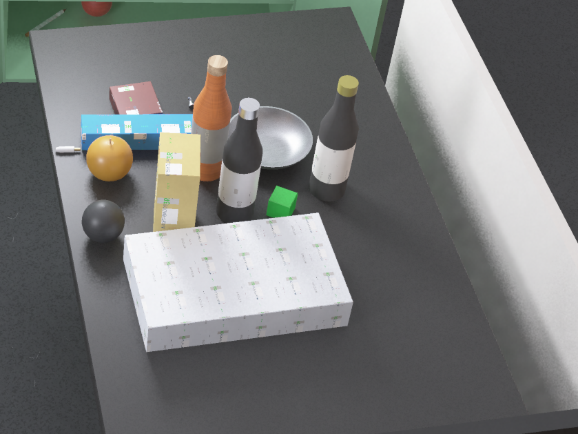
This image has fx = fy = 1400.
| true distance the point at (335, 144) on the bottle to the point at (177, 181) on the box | 0.28 m |
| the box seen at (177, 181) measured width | 0.06 m |
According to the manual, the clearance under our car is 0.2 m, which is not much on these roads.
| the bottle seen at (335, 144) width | 0.06 m |
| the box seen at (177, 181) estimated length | 0.15 m |
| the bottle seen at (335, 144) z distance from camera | 2.18 m |
